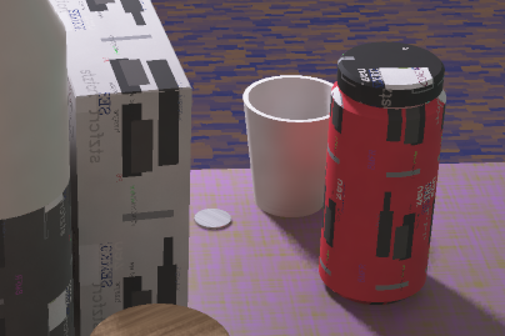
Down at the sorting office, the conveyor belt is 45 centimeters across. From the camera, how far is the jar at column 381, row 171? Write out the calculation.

Actual span ≈ 15.6 cm
Edges: (365, 302), (394, 43)
Apparent span = √((394 - 365)² + (302 - 43)²) = 261 px
Focal length ≈ 1690 px
Distance = focal length × actual span / apparent span = 1690 × 15.6 / 261 = 101.0 cm
